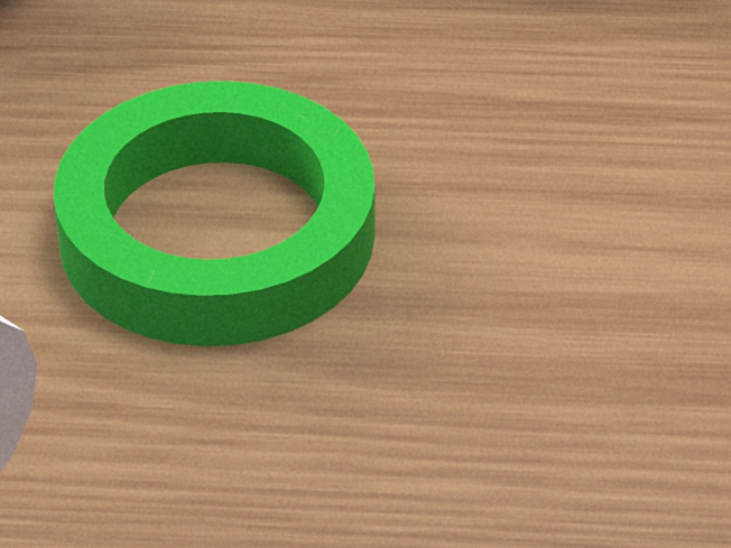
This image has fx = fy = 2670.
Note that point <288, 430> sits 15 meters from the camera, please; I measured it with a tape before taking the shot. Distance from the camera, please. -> 15 meters can't be right. It looks like about 0.871 meters.
